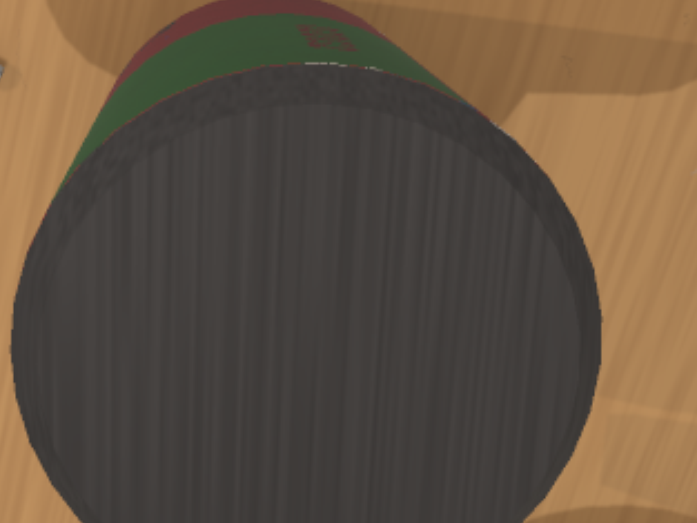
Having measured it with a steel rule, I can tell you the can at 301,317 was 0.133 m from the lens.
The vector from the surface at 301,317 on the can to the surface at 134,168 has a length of 0.027 m.
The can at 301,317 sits 0.133 m from the camera.
